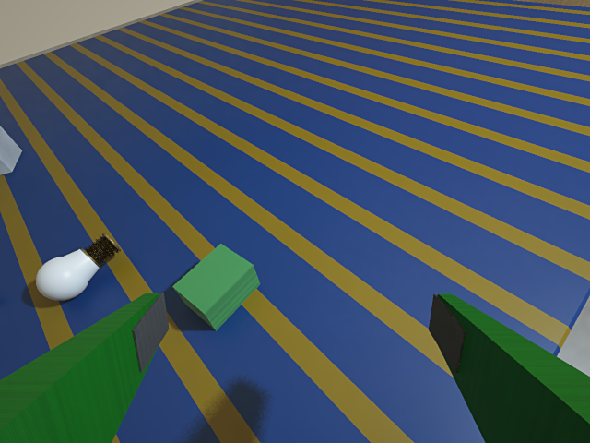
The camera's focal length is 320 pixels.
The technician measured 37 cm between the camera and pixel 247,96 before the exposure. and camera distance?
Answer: 37 cm
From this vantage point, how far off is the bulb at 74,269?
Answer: 19.4 cm
